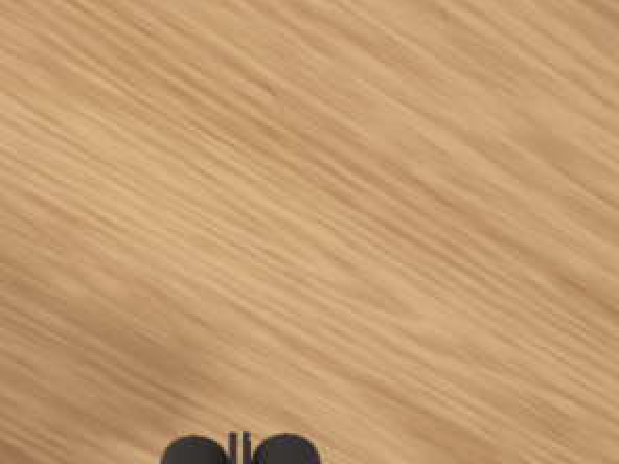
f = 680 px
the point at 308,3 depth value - 16.4 centimeters.
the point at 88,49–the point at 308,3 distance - 5.2 centimeters.
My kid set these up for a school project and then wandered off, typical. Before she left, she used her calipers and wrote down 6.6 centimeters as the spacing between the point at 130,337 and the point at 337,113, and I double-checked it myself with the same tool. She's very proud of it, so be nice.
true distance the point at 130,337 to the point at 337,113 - 6.6 centimeters.
